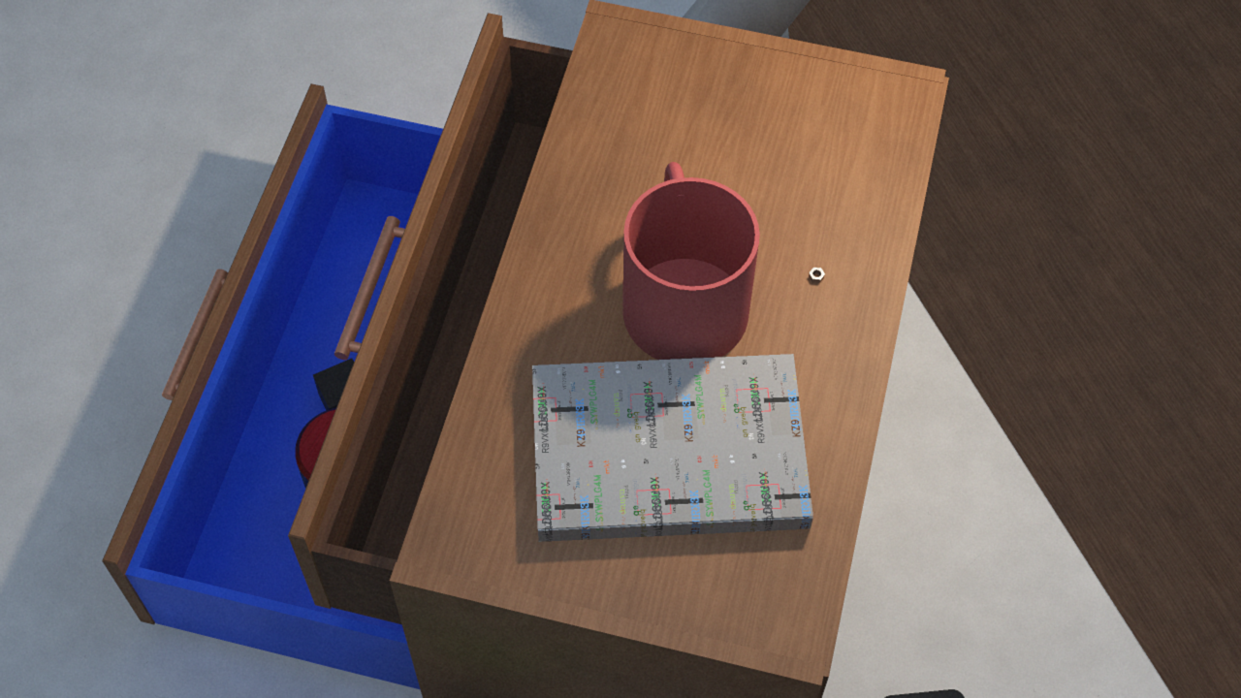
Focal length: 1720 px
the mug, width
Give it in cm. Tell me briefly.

The true width of the mug is 8.6 centimeters.

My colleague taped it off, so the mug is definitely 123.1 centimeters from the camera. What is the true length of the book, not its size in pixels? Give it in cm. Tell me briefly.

Along its longest axis, the book measures 17.9 centimeters.

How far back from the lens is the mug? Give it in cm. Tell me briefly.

In camera coordinates, the mug has a depth of 123.1 centimeters.

